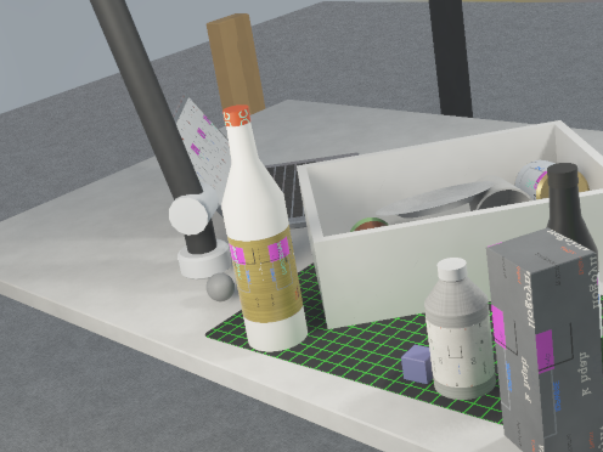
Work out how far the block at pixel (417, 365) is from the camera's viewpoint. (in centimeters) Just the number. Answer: 110.7
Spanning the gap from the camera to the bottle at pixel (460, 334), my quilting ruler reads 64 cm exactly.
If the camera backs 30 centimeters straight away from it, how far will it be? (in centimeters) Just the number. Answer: 94
